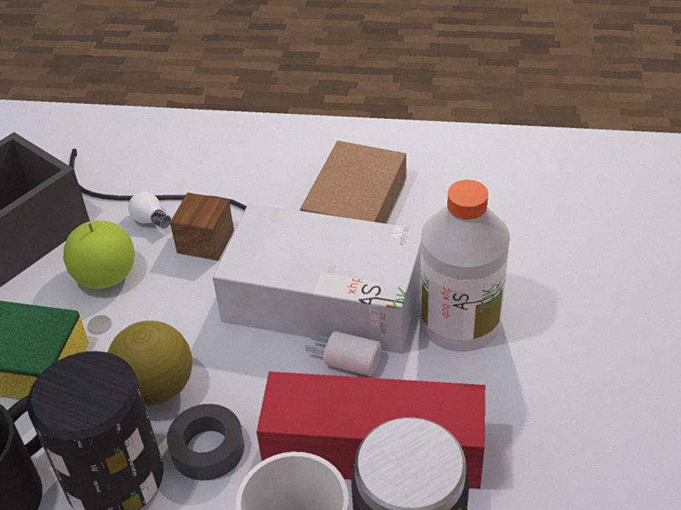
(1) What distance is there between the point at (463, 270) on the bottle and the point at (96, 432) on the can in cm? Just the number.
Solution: 29
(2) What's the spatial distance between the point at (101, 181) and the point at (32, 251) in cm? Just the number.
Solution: 12
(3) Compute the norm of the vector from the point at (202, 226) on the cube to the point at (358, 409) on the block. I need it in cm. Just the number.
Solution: 25
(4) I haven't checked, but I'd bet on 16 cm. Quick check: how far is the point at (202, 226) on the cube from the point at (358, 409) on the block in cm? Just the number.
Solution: 25
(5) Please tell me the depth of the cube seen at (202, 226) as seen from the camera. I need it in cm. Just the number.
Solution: 88
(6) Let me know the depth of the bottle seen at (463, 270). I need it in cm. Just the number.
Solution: 75
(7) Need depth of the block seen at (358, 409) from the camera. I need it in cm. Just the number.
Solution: 71
